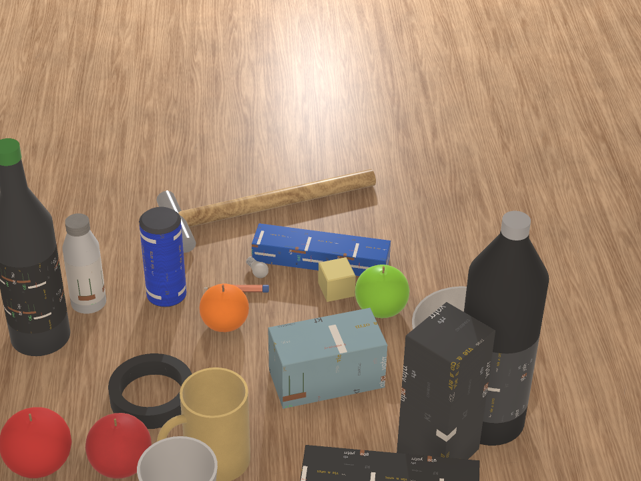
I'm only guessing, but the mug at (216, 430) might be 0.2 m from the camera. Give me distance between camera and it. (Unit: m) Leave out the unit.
1.4
